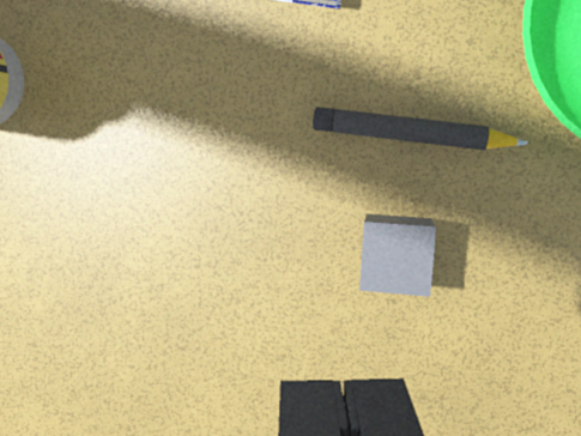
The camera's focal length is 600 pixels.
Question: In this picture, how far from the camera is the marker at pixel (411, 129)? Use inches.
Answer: 12.3

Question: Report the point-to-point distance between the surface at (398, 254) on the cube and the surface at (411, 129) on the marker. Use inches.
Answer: 2.6

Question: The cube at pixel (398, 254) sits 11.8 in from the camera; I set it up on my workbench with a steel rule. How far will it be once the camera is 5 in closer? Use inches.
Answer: 6.8

